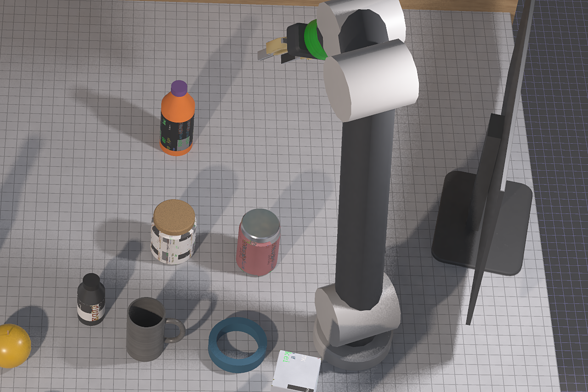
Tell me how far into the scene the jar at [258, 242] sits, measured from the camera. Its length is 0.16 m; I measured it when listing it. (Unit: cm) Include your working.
Physical size = 16.0 cm (as stated)
Edges: (255, 275), (261, 208)
Apparent size = √((261 − 255)² + (275 − 208)²) = 67 px
Focal length ≈ 2070 px
Depth = focal length × physical size / apparent size = 2070 × 16.0 / 67 = 494.3 cm
